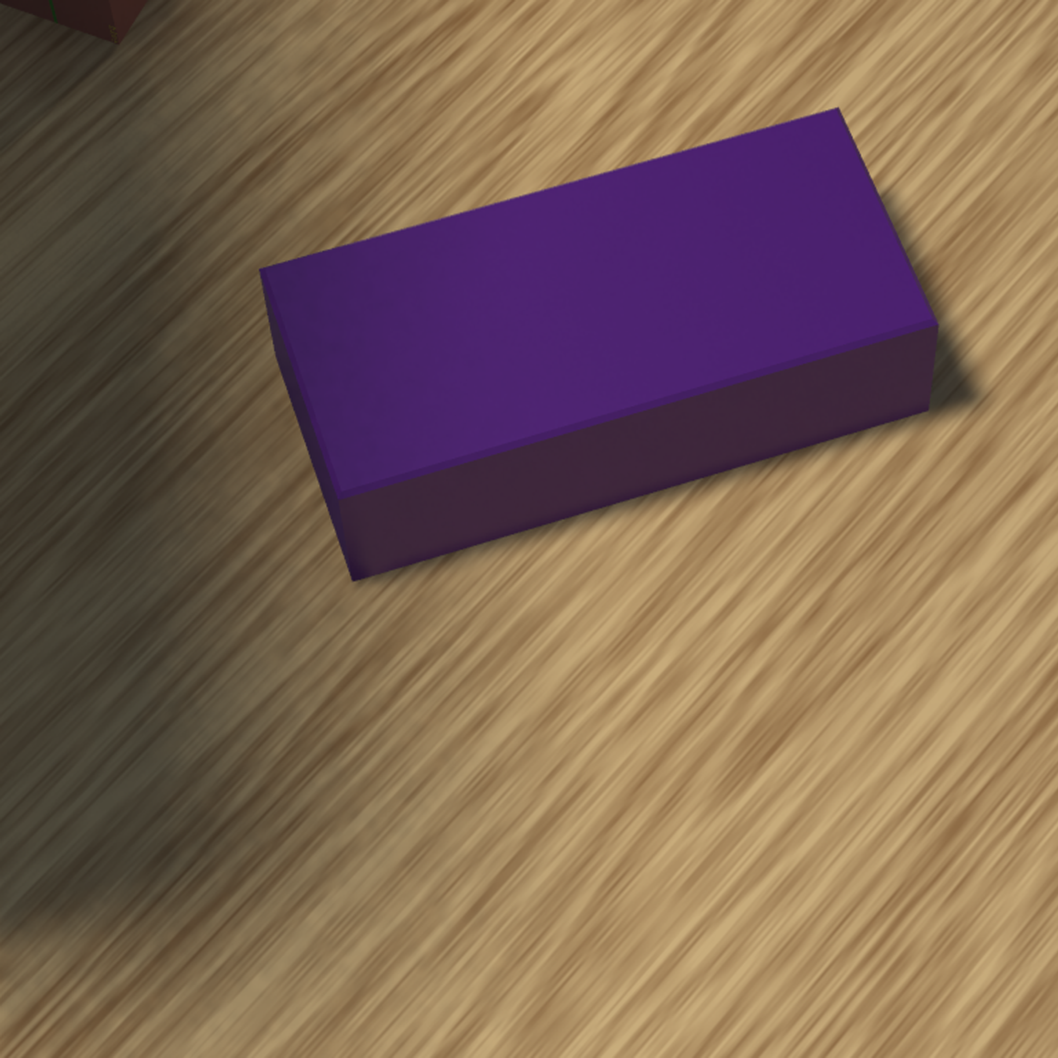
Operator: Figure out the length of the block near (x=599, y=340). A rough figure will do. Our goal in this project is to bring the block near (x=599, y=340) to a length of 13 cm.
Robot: About 10 cm
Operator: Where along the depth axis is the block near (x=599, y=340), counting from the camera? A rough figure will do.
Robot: About 53 cm
